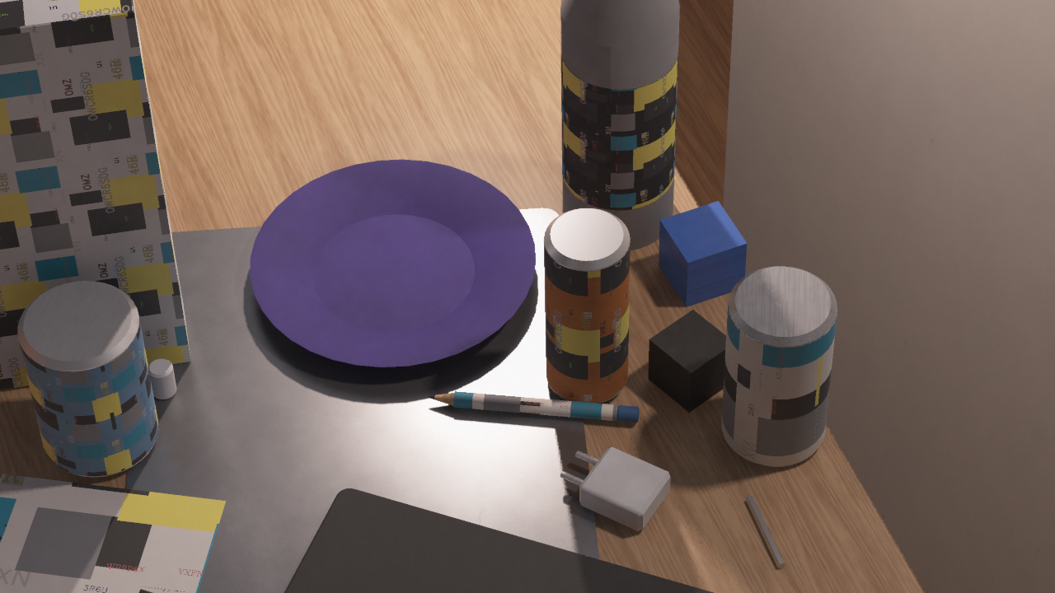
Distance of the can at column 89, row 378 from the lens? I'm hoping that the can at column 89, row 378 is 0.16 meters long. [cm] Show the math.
True span ≈ 12.6 cm
Endpoints: (69, 282), (108, 475)
Span in the image = √((108 - 69)² + (475 - 282)²) = 197 px
Focal length ≈ 2720 px
Depth = focal length · true span / span in the image = 2720 · 12.6 / 197 = 174.0 cm
